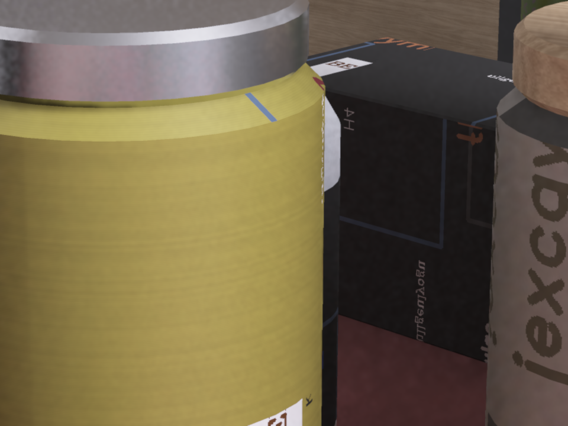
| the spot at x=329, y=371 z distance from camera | 22.1 inches |
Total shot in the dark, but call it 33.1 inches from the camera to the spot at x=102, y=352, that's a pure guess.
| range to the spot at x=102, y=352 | 16.7 inches |
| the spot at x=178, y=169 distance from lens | 16.3 inches |
